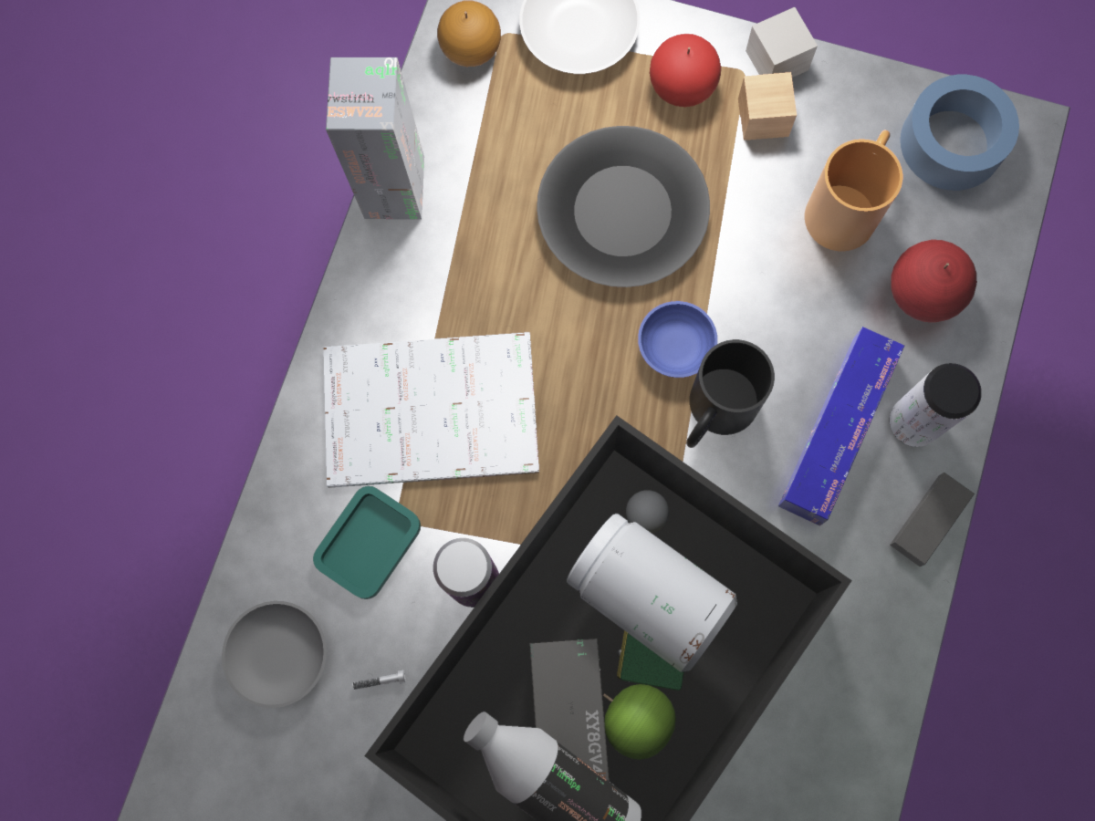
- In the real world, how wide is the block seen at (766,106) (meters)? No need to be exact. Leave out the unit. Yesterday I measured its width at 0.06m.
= 0.06
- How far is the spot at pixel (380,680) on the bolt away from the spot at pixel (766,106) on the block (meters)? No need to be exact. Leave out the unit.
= 0.74
